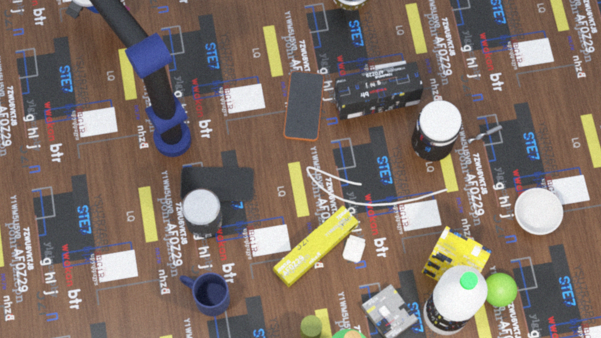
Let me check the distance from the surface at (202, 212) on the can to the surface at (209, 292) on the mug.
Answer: 0.17 m
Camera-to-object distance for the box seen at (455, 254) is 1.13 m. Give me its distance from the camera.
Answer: 1.13 m
